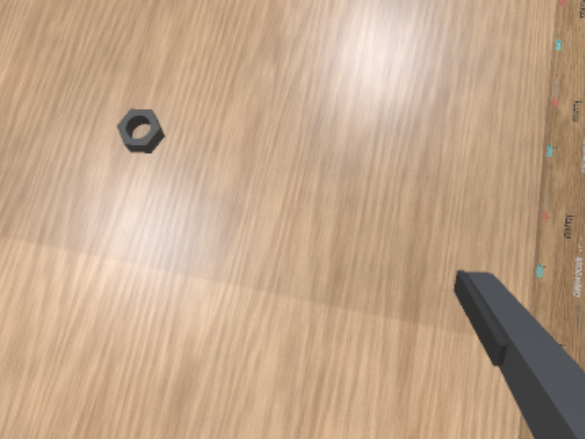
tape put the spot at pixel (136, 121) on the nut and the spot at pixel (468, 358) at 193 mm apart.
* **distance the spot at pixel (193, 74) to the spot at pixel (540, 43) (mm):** 177
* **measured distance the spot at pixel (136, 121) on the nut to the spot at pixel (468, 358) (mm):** 193
